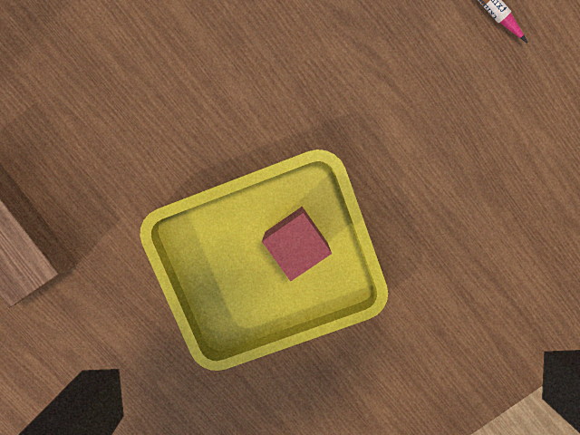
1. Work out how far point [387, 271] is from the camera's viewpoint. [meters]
0.272 m
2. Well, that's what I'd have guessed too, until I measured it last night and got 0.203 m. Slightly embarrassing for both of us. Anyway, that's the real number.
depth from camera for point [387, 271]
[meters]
0.203 m
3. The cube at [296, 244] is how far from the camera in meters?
0.176 m
